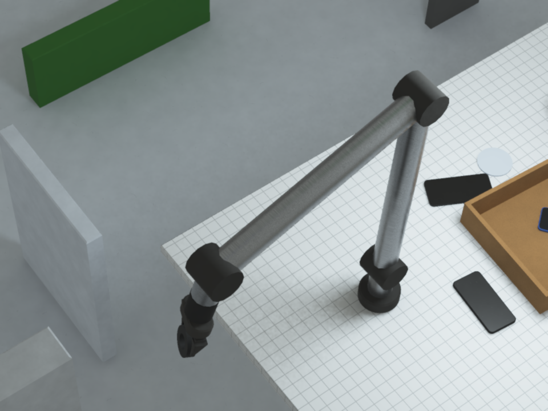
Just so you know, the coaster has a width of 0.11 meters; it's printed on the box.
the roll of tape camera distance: 3.46 meters
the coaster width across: 0.11 meters
